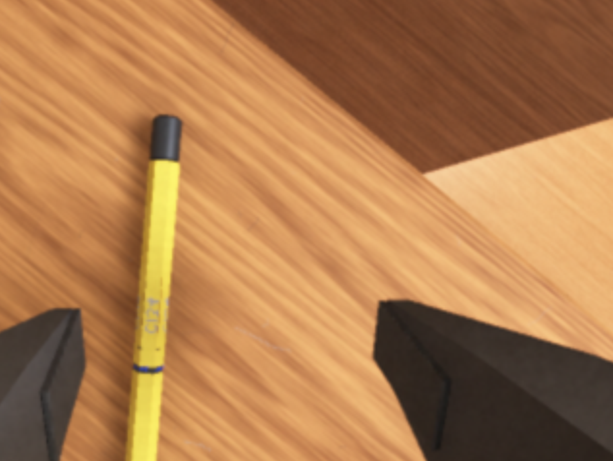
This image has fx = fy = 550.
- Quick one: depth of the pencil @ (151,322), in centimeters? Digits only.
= 15.9
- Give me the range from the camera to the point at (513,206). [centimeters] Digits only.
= 121.2
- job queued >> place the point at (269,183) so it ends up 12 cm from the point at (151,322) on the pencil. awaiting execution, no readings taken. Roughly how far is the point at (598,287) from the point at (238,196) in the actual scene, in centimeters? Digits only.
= 122.5
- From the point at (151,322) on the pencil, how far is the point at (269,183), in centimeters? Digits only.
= 5.8
